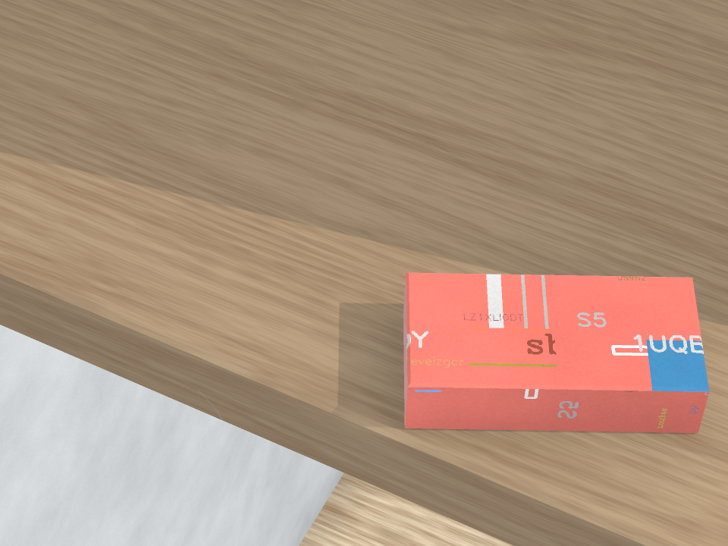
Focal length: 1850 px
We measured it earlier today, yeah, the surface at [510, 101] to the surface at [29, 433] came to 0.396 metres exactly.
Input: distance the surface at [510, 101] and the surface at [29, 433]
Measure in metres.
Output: 0.396 metres
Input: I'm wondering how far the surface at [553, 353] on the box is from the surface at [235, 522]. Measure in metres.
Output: approx. 0.788 metres
